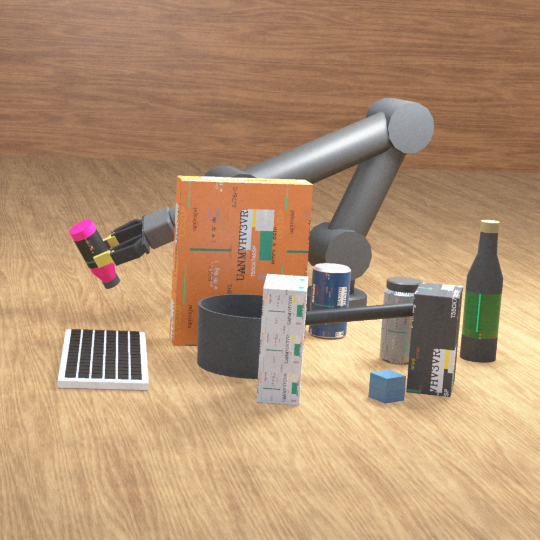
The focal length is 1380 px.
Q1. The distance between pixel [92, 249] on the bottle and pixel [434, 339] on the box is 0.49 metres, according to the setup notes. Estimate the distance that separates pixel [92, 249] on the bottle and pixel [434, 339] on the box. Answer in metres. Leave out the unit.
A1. 0.49

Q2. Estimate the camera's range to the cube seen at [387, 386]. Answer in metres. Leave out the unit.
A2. 1.48

